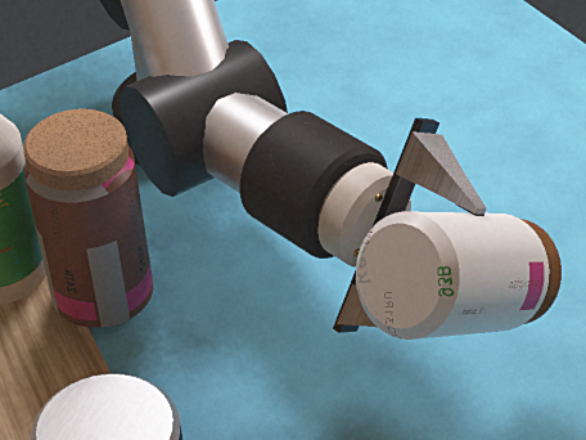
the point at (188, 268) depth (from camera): 983 millimetres.
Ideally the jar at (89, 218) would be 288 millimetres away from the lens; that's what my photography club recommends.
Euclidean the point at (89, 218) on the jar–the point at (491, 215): 234 millimetres.
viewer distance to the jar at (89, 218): 875 millimetres.
